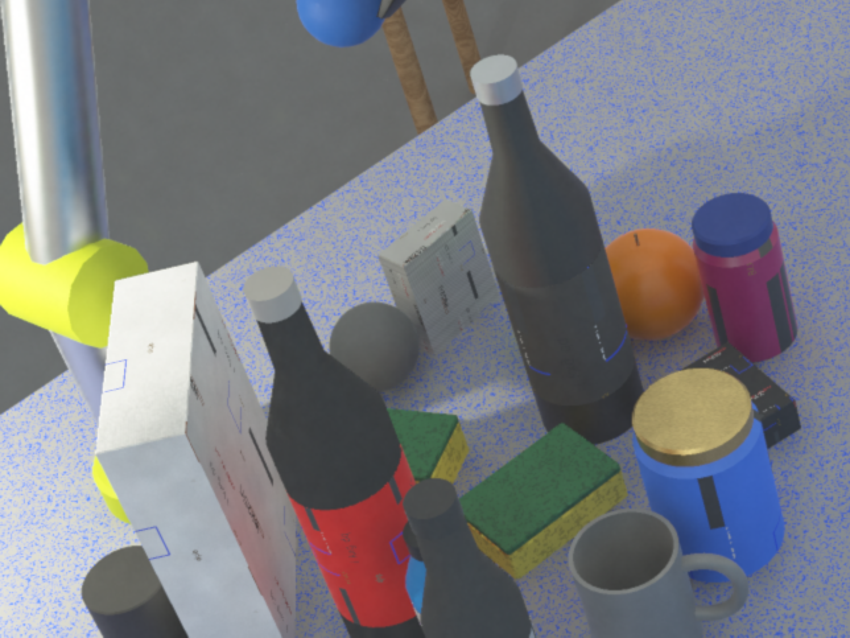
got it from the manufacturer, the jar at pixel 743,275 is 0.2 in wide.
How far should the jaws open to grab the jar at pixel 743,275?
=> That 0.2 in doesn't fit this picture. I'd estimate 0.2 feet.
